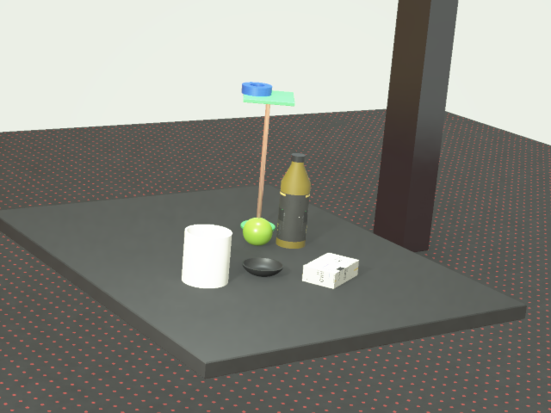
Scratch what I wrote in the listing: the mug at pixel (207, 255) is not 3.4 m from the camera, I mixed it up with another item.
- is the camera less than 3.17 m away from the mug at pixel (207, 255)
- yes
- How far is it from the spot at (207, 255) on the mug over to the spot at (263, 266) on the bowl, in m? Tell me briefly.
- Roughly 0.19 m in a straight line.
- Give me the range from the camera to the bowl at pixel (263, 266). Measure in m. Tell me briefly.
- Close to 2.64 m.
